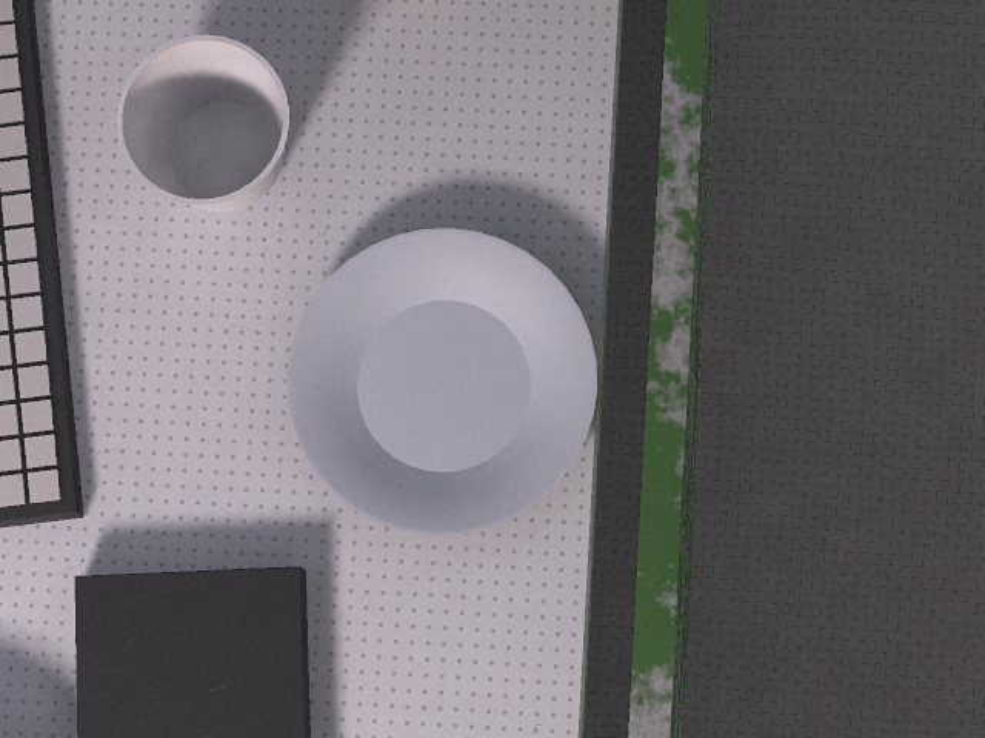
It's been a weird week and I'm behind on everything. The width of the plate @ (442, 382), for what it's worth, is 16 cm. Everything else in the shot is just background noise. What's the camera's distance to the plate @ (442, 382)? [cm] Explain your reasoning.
Real size = 16.0 cm (your figure)
Edges: (332, 491), (550, 273)
Size in pixels = sqrt((550 - 332)**2 + (491 - 273)**2) = 308 px
Focal length ~ 3390 px
Distance from the camera = focal length * real size / size in pixels = 3390 * 16.0 / 308 = 176.1 cm
